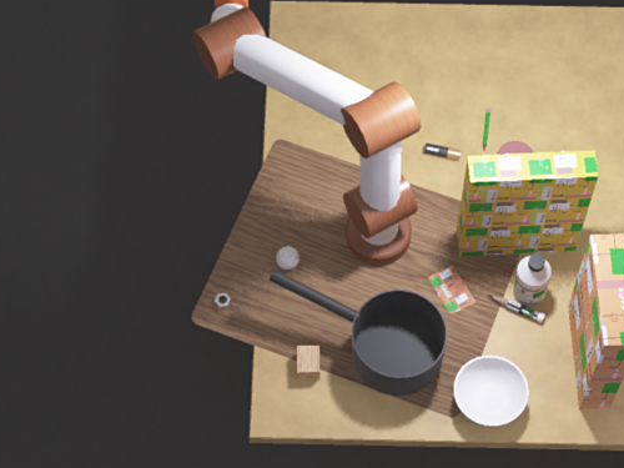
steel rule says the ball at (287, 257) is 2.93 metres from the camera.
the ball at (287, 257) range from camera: 2.93 metres.
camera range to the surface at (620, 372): 2.68 metres.
